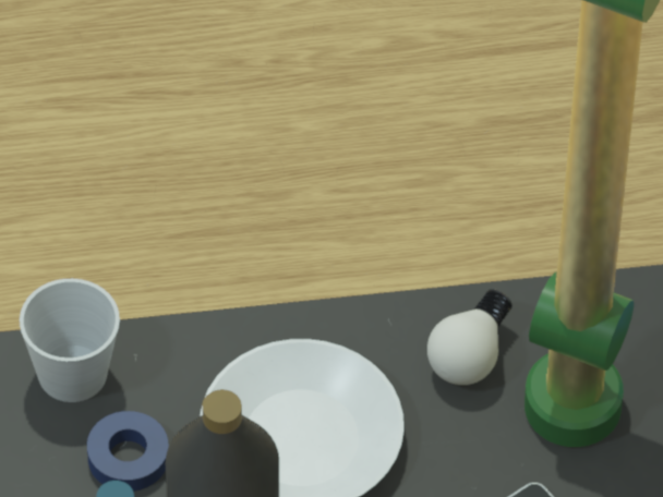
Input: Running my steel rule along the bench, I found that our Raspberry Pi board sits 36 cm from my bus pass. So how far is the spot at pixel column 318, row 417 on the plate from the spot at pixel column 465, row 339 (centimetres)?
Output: 14
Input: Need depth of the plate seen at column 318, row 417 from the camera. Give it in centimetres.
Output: 398
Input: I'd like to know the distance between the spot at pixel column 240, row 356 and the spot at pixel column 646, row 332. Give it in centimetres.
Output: 34
